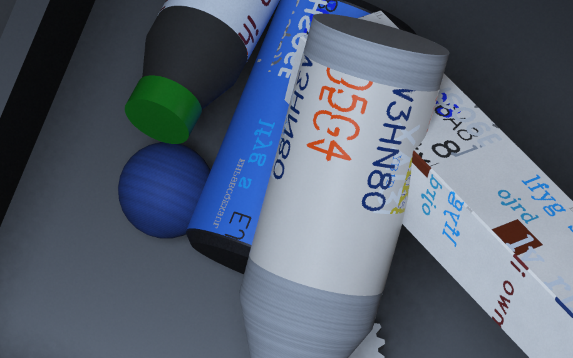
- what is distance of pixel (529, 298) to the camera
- 41.7 inches
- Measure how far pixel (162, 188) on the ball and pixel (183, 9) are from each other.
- 3.2 inches
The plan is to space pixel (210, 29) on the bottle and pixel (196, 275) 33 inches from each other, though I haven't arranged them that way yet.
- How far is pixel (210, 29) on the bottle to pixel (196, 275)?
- 5 inches
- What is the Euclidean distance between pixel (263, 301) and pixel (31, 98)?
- 6.2 inches
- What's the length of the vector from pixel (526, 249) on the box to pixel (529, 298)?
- 0.7 inches
